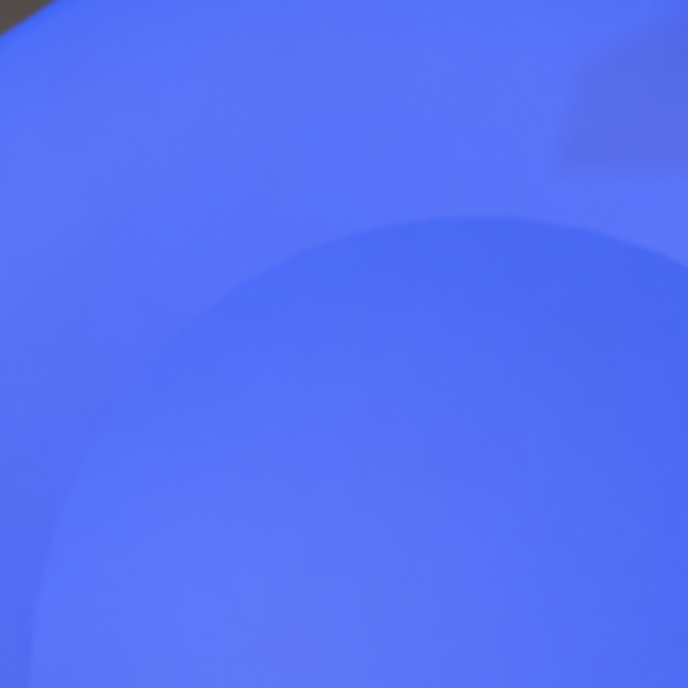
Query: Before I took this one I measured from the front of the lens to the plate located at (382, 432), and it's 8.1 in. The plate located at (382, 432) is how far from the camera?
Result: 8.1 in.
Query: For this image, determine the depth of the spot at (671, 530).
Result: ~8.1 in.
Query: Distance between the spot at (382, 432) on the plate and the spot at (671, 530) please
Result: ~2.2 in.
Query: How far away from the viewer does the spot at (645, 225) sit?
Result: ~8.8 in.
